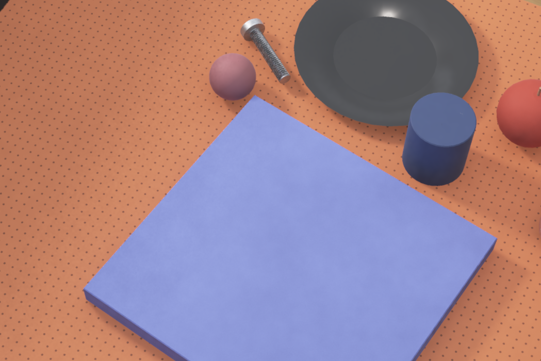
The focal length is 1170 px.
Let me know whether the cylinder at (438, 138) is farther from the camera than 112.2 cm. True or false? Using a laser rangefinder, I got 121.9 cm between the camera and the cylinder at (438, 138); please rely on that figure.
true
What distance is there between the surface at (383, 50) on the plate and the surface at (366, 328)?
about 36.6 cm
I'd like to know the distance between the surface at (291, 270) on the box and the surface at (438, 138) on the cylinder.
about 20.5 cm
